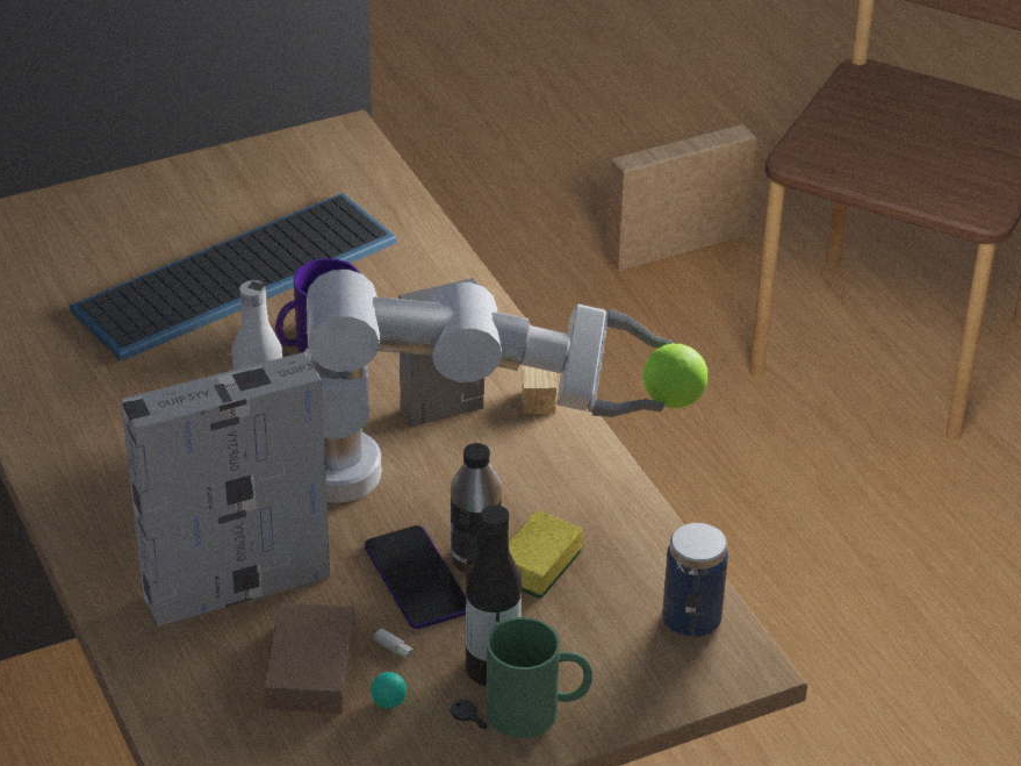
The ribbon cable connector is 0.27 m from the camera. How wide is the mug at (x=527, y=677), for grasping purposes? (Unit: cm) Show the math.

Distance from the camera ≈ 263.1 cm
Edges: (486, 714), (559, 641)
Size in the image = √((559 − 486)² + (714 − 641)²) = 103 px
Focal length ≈ 2440 px
True size = distance from the camera × size in the image / focal length = 263.1 × 103 / 2440 = 11.1 cm
